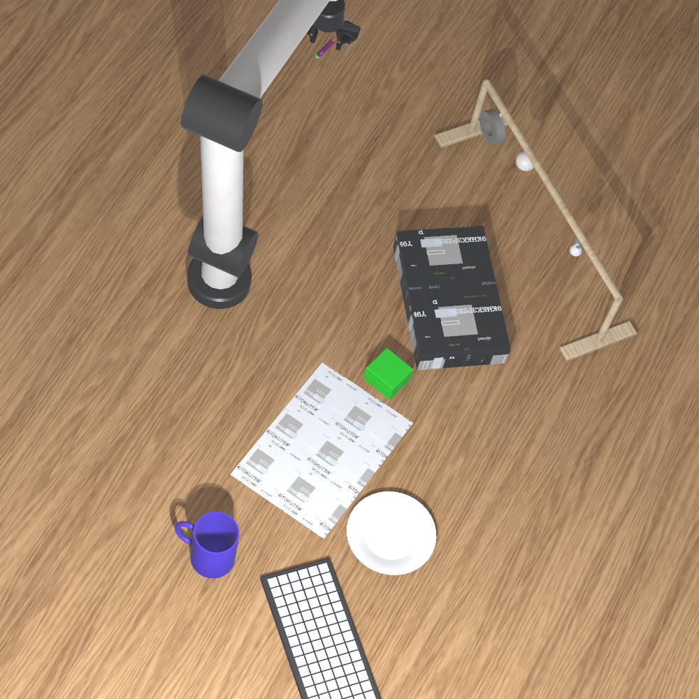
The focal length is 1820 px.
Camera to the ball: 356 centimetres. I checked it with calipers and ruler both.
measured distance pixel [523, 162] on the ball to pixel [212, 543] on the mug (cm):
98
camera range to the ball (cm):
356
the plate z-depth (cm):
330
